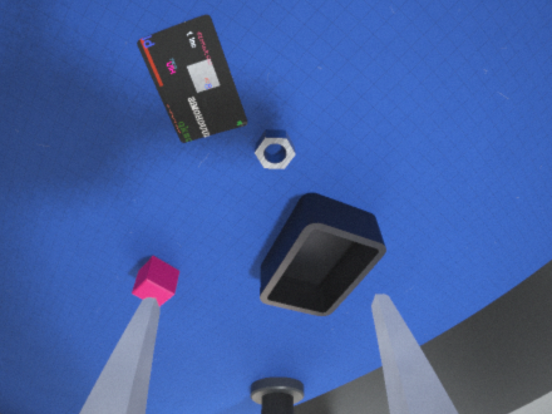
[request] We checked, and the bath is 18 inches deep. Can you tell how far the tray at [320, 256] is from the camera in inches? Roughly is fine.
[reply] The range from the camera to the tray at [320, 256] is 13 inches.
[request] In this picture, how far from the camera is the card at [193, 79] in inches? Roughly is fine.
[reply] Measured from the camera, the card at [193, 79] is 9 inches away.
